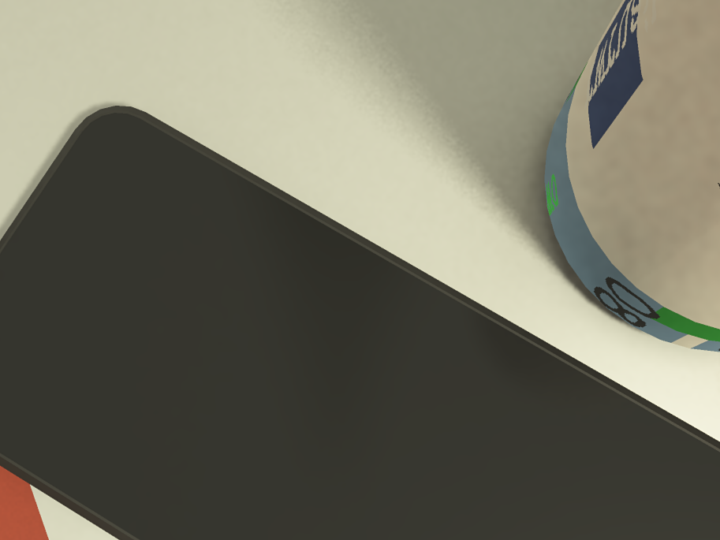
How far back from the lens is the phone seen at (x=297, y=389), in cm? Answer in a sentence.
I'd estimate 20.3 centimetres.

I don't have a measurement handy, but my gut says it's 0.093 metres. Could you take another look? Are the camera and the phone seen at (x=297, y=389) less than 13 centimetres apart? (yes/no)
No.

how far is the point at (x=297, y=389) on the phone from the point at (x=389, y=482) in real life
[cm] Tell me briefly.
Roughly 2.3 centimetres.

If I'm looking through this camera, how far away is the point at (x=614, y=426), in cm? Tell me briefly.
Somewhere near 20.3 centimetres.

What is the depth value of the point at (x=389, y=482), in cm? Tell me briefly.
Somewhere near 20 centimetres.

